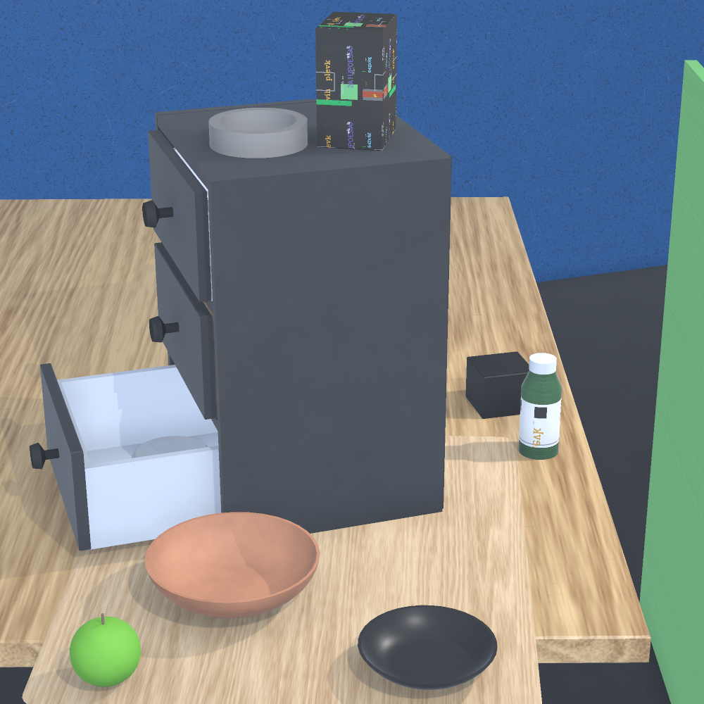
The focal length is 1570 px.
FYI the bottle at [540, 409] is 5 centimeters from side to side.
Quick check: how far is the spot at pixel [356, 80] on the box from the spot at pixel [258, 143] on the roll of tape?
About 13 centimeters

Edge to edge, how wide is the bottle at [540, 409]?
5 centimeters

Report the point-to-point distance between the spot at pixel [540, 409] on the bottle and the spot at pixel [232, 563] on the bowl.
About 46 centimeters

